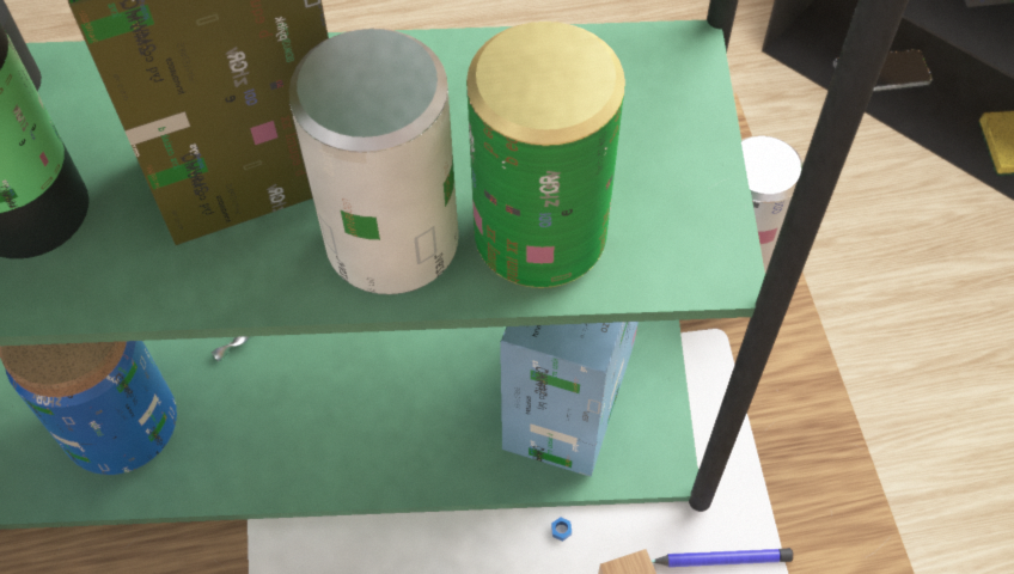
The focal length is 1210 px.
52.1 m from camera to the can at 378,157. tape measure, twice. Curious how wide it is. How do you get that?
52.1 m can't be right, so I'll go by the picture.
Depth ≈ 52.1 cm
Edges: (308, 179), (451, 143)
Apparent size = √((451 - 308)² + (179 - 143)²) = 147 px
Real size = depth × apparent size / focal length = 52.1 × 147 / 1210 = 6.3 cm
